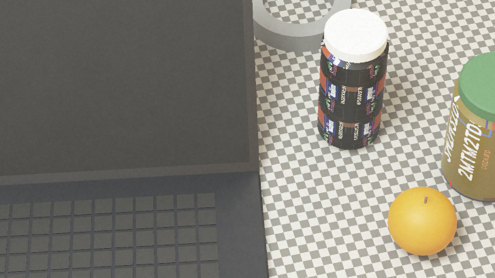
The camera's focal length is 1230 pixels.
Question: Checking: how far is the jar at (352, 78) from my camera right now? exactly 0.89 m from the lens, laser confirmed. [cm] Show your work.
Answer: Distance ≈ 89.0 cm (from the question)
No estimate is needed, so the answer is 89.0 cm.
